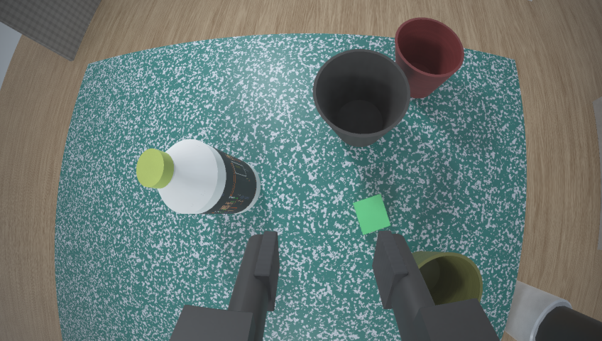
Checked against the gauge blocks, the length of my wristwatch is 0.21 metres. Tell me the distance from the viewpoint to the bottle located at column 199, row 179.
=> 0.214 metres or so.
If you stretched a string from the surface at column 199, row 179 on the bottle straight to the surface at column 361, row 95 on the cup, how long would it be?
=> Around 0.213 metres.
